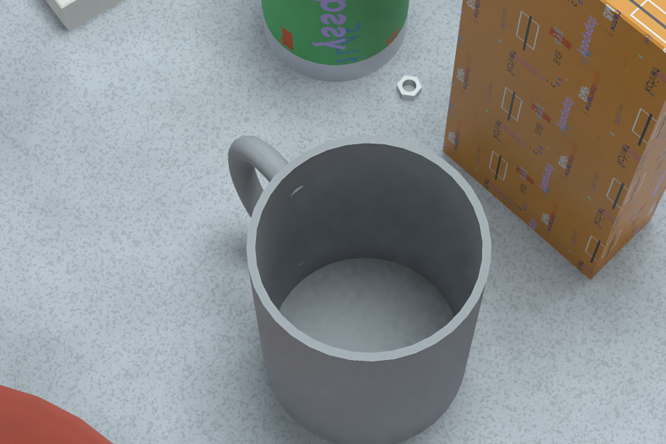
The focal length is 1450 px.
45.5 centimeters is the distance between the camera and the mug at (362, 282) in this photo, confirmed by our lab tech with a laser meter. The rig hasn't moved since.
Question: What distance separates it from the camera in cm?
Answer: 45.5 centimeters.

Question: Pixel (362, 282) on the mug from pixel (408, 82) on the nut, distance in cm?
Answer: Approximately 7.4 centimeters.

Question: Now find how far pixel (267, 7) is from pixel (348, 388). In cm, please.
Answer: Approximately 14.5 centimeters.

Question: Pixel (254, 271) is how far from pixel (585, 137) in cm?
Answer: Approximately 9.8 centimeters.

